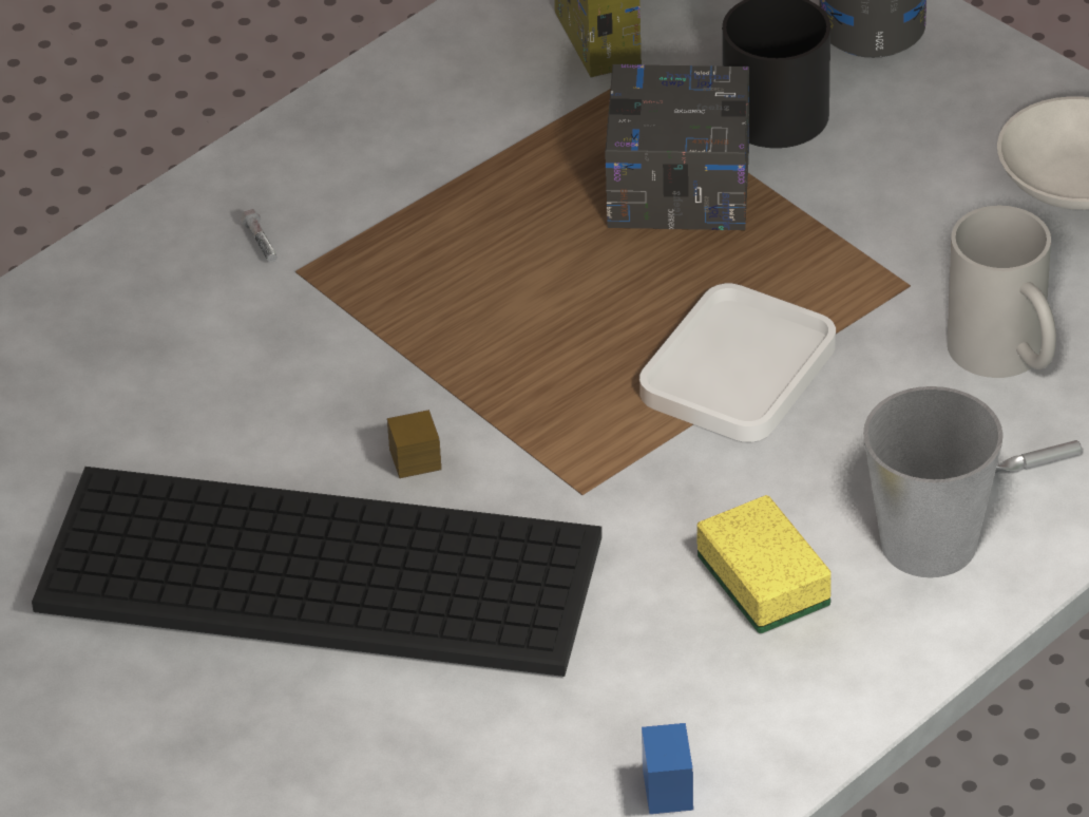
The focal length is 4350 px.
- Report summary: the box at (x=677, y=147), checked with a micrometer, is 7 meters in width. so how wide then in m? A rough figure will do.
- I think there's been a mix-up: it looks like 0.1 meters, not 7 meters.
